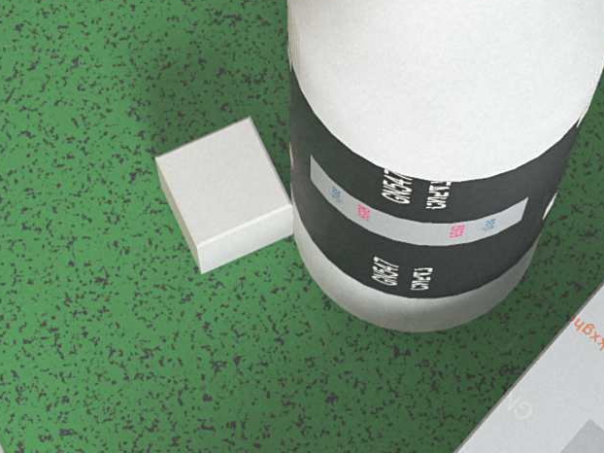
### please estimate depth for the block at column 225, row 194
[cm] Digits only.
63.6

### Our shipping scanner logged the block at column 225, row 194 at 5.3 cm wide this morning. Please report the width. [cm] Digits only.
5.3

